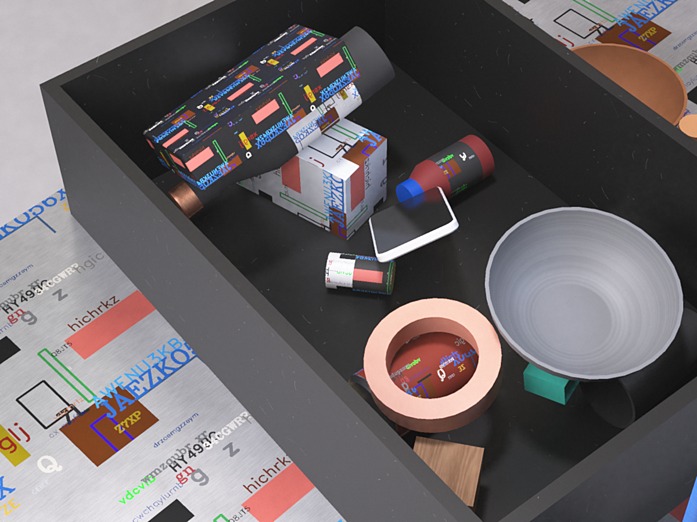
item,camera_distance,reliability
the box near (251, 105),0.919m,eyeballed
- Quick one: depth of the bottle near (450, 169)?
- The bottle near (450, 169) is at a depth of 1.343m.
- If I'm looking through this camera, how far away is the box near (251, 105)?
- The range from the camera to the box near (251, 105) is 1.179m.
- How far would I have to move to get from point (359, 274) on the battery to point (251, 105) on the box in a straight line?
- The Euclidean distance from point (359, 274) on the battery to point (251, 105) on the box measures 0.196m.
